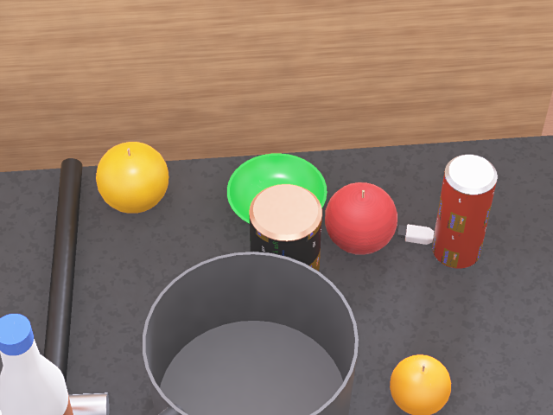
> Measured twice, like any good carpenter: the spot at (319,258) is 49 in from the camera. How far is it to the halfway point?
That comes to 24.5 in.
